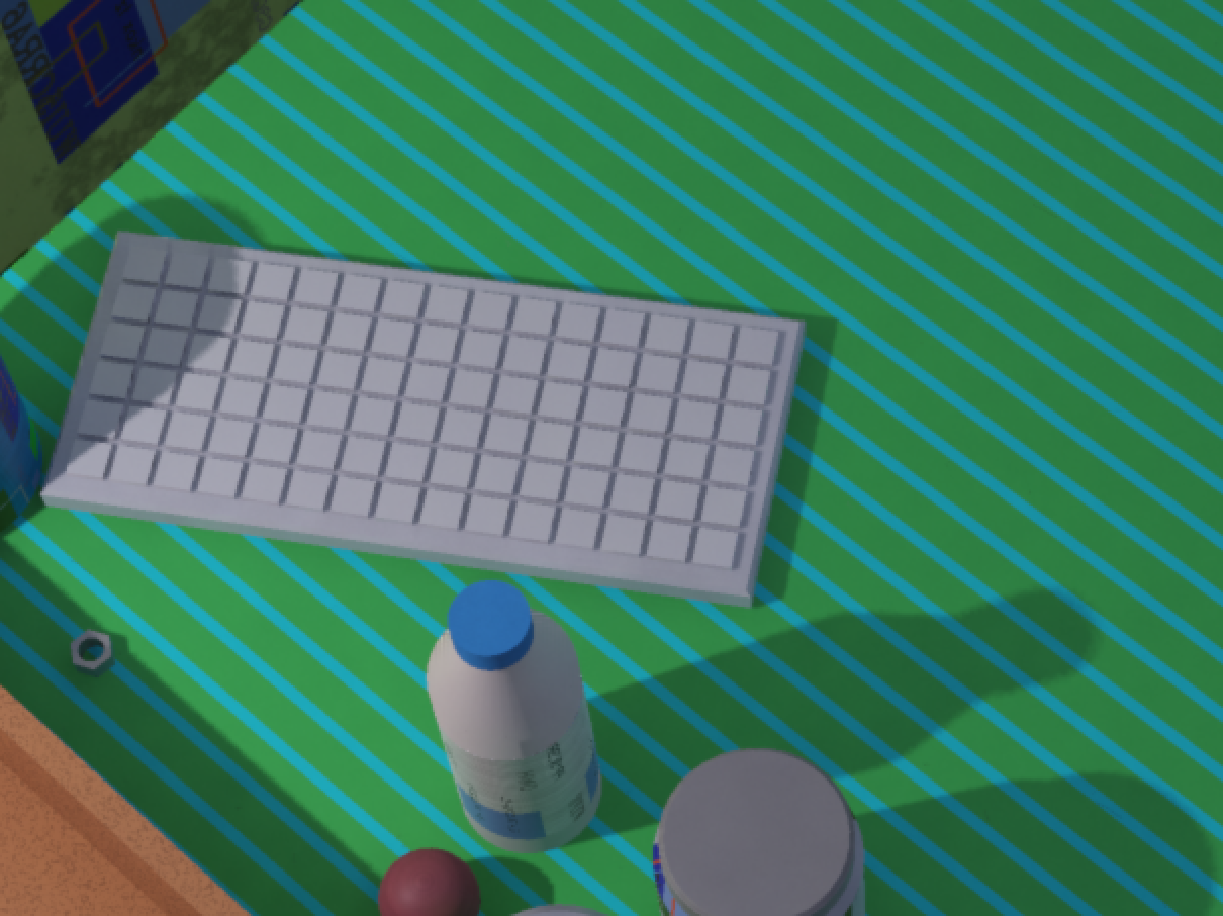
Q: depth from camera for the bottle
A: 1.26 m
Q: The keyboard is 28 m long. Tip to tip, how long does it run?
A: 28 m can't be right. It looks like about 0.3 m.
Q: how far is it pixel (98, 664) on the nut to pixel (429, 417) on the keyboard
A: 0.17 m
